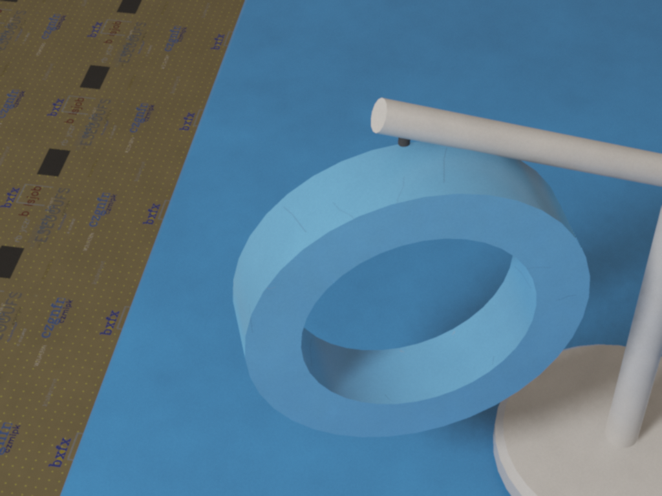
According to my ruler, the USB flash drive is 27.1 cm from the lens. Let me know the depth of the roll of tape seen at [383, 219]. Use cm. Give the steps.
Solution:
True size ≈ 10.7 cm
Opposite edges: (239, 328), (580, 246)
Apparent size = sqrt((580 - 239)^2 + (328 - 246)^2) = 351 px
Focal length ≈ 1280 px
Distance from the camera = focal length * true size / apparent size = 1280 * 10.7 / 351 = 39.0 cm
